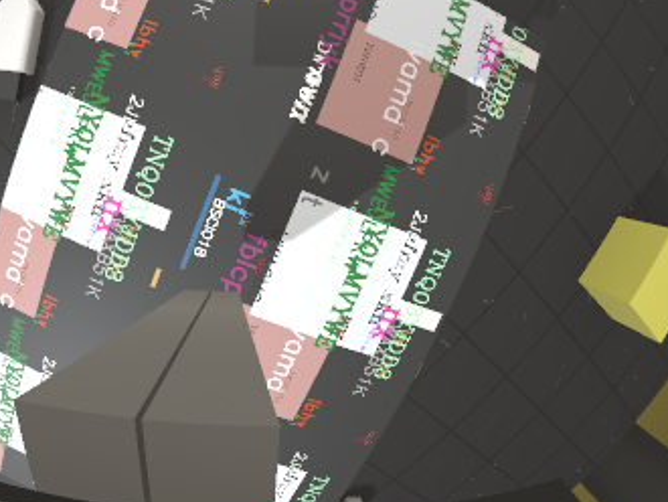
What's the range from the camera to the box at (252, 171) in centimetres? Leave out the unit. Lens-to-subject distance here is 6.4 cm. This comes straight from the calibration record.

6.4

